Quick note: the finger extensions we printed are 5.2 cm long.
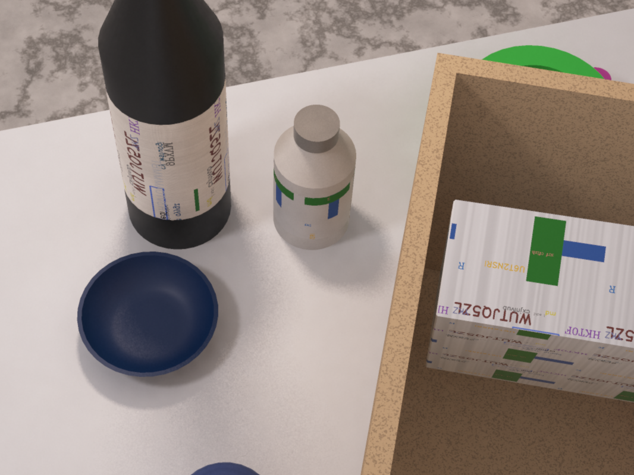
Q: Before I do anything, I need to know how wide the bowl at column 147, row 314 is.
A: The bowl at column 147, row 314 measures 9.5 cm across.
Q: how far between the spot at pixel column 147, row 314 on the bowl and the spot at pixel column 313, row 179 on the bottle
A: A string stretched from the spot at pixel column 147, row 314 on the bowl to the spot at pixel column 313, row 179 on the bottle would measure 15.1 cm.
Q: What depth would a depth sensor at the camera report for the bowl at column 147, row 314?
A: The bowl at column 147, row 314 has a depth from the camera of 83.8 cm.
